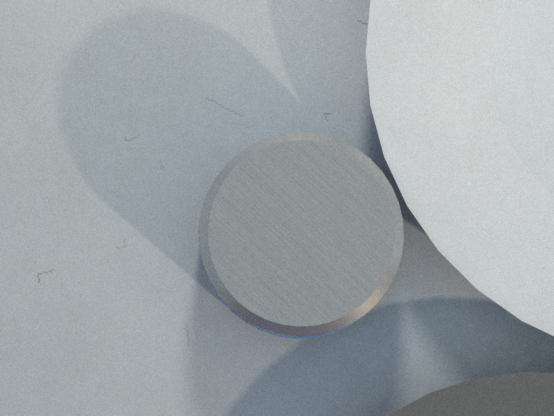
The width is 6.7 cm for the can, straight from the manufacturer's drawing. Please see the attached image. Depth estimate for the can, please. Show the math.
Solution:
Actual size = 6.7 cm (as stated)
Opposite edges: (214, 289), (387, 180)
Size in the image = √((387 - 214)² + (289 - 180)²) = 204 px
Focal length ≈ 1640 px
Distance = focal length × actual size / size in the image = 1640 × 6.7 / 204 = 53.9 cm
